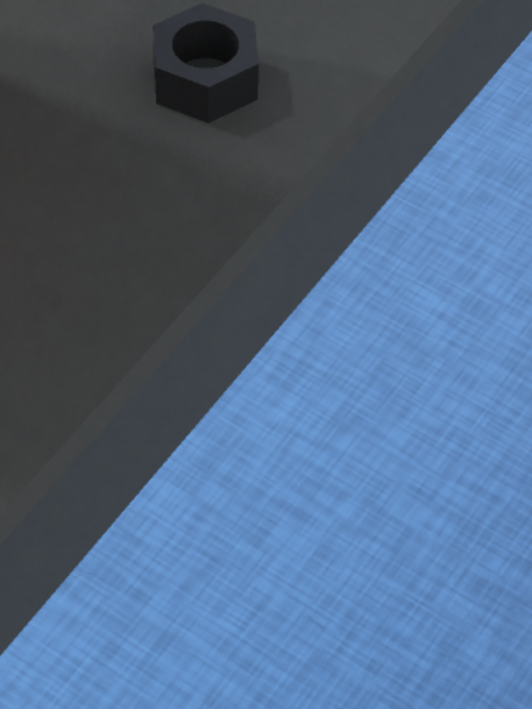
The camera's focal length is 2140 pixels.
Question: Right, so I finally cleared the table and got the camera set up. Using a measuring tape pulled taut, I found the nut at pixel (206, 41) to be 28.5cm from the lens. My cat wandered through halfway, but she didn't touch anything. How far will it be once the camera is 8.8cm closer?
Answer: 19.7cm.

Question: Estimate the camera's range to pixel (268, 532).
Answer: 90.7cm.

